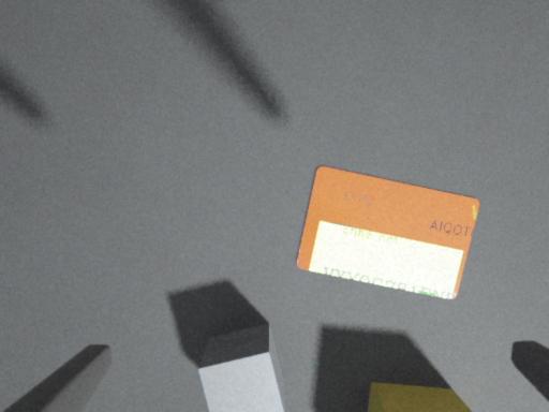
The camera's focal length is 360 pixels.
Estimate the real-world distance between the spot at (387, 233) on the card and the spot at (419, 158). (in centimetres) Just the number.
4.2

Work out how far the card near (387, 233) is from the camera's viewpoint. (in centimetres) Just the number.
18.7

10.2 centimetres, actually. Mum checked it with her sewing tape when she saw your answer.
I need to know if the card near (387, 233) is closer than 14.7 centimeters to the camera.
yes

